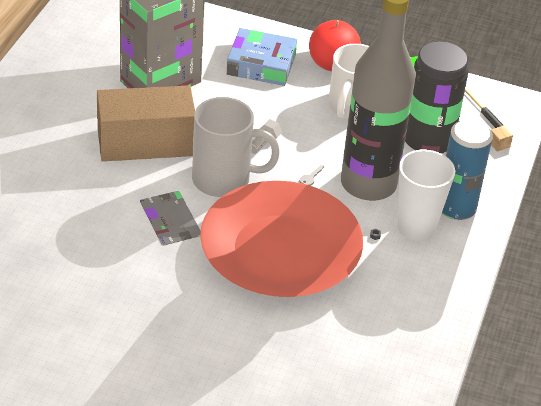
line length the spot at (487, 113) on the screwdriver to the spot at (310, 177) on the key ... 0.29 meters.
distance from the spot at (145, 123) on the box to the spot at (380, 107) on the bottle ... 0.31 meters.
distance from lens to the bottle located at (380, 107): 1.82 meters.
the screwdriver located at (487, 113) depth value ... 2.07 meters.
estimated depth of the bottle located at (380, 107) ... 1.82 meters.
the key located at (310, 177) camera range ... 1.94 meters.
